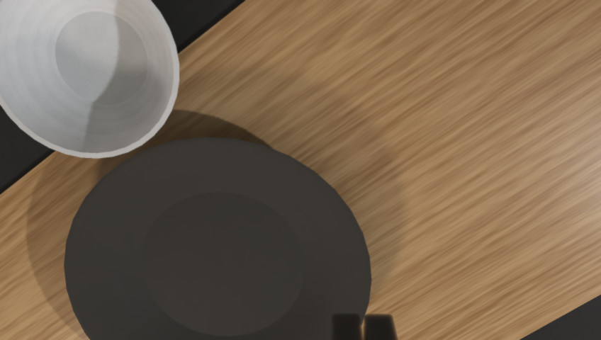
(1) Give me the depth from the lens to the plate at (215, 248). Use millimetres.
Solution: 323
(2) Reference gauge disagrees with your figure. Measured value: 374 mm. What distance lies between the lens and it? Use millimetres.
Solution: 374
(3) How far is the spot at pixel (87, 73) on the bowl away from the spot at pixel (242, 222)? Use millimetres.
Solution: 147
